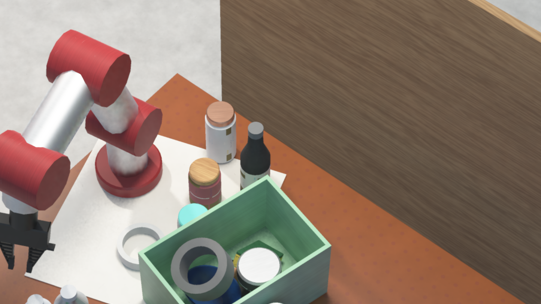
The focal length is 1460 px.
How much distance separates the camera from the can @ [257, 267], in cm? around 275 cm
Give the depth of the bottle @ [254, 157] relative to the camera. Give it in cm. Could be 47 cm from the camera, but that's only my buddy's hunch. around 285 cm
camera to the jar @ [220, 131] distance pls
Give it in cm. around 295 cm
